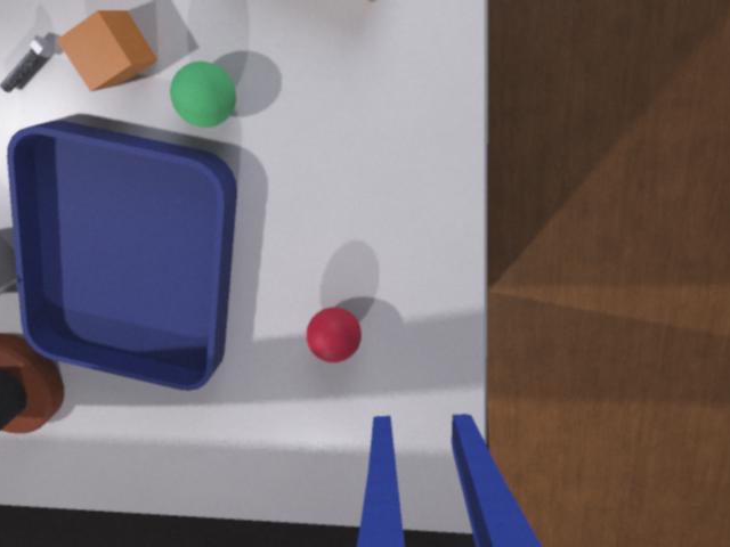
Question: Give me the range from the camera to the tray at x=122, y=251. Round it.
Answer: 18 inches

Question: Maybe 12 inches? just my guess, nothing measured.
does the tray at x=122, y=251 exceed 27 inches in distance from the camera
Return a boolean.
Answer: False

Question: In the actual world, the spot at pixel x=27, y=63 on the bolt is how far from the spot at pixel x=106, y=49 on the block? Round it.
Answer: 3 inches

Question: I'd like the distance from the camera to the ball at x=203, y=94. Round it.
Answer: 14 inches

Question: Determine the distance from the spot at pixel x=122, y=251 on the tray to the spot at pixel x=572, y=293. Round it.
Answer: 37 inches

